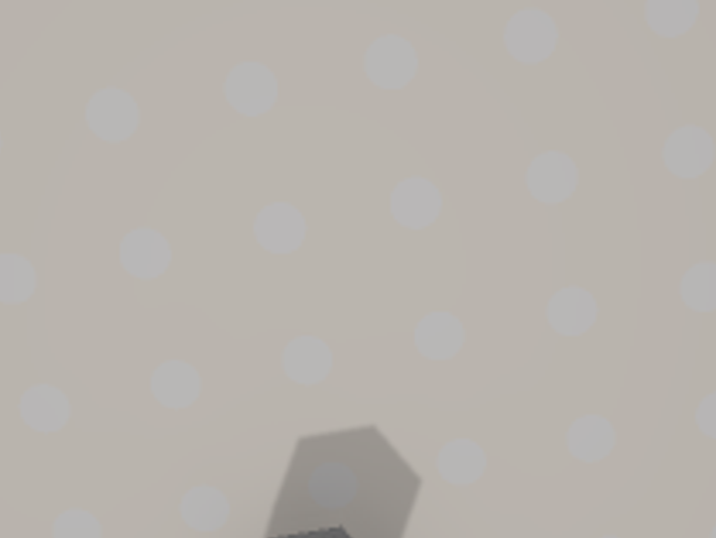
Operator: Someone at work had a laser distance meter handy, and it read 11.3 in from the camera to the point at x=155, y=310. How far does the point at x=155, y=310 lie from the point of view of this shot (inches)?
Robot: From what you told me, 11.3 in.
